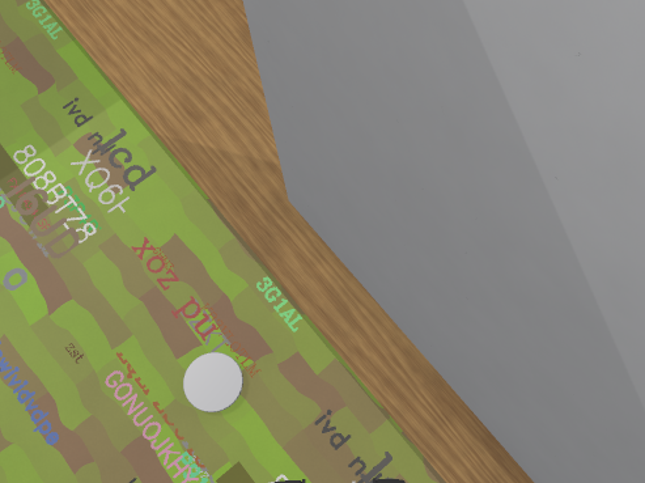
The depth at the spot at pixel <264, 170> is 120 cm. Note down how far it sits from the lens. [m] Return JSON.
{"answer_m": 1.2}
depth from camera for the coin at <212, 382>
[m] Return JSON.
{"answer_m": 0.256}
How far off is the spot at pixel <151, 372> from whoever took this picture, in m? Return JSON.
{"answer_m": 0.261}
